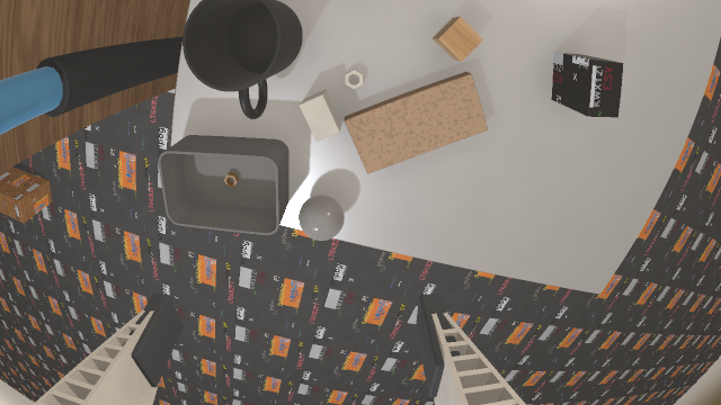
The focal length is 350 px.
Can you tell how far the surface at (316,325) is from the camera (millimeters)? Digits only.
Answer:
1566
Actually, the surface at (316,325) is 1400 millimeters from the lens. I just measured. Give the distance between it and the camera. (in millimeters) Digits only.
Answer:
1400
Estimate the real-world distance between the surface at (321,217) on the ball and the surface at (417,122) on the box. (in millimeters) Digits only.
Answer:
138
